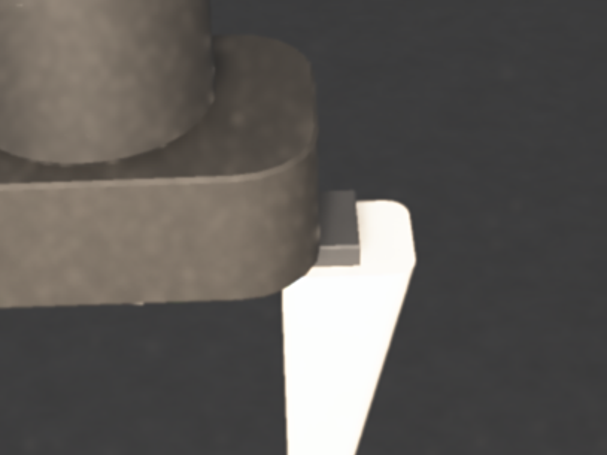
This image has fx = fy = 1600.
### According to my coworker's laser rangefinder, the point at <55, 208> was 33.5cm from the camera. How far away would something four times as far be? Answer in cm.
134cm.

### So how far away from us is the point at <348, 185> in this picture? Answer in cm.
About 320.1cm.

